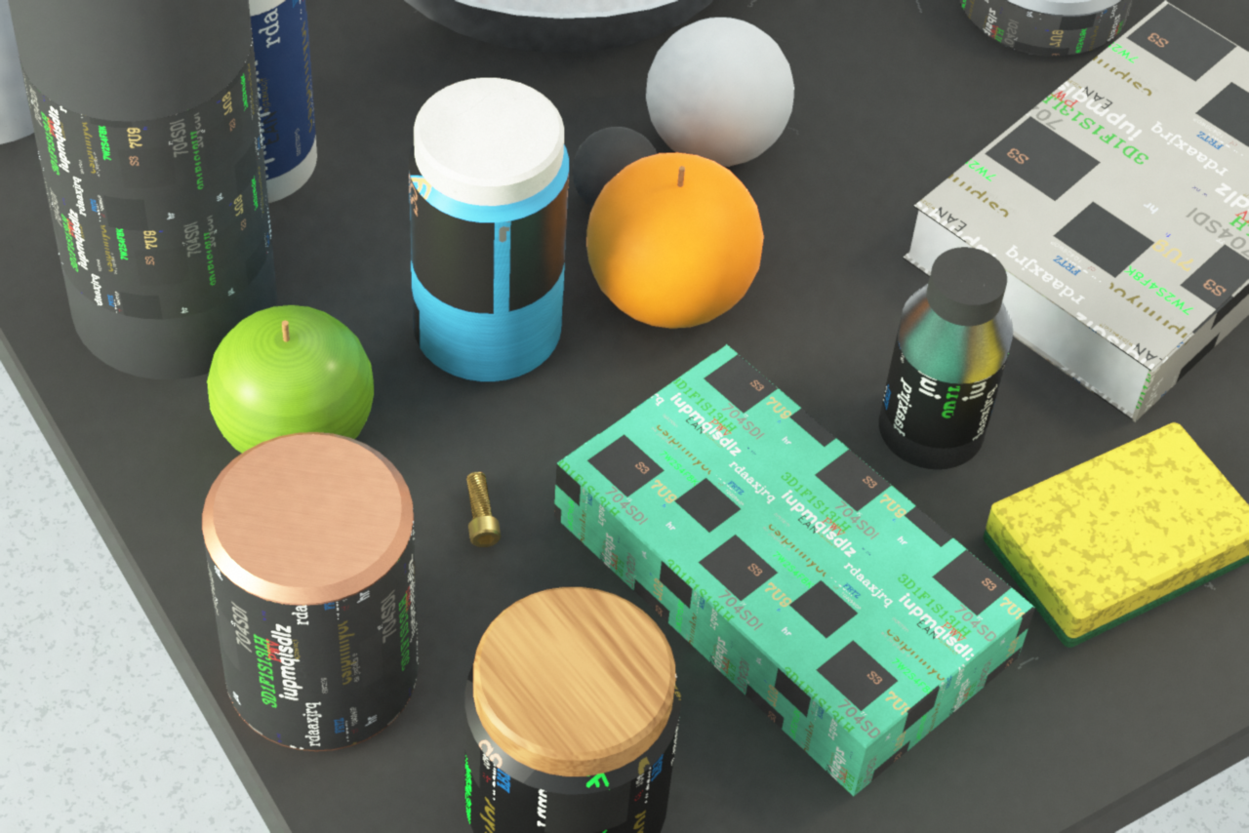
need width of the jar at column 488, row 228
About 6.2 centimetres.
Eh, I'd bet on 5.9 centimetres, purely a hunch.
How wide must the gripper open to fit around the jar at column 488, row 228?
6.2 centimetres
